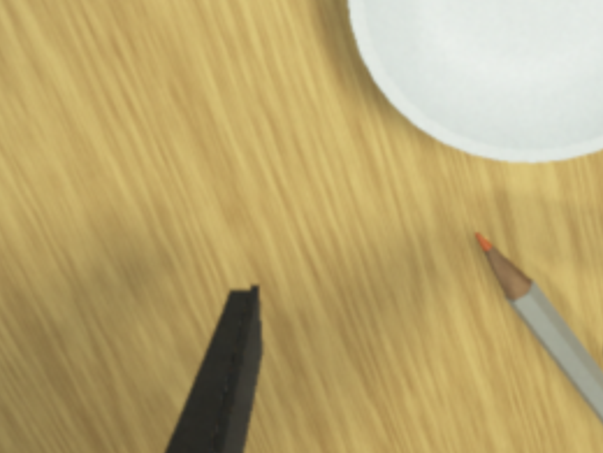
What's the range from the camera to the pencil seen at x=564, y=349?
Roughly 0.234 meters

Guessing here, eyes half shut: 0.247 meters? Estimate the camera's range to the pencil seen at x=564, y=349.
Roughly 0.234 meters

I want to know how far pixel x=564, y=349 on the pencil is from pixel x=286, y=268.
Roughly 0.075 meters

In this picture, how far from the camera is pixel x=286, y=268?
Roughly 0.236 meters

